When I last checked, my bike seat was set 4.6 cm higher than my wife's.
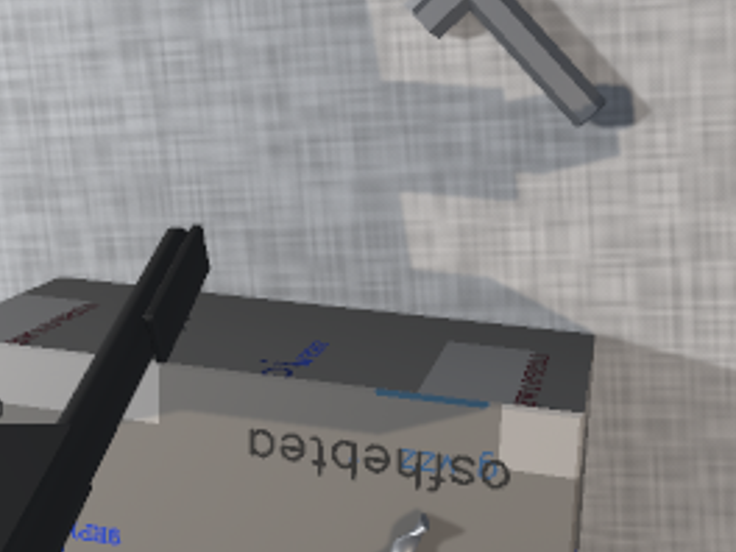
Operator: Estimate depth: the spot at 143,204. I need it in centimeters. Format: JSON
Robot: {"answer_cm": 24.1}
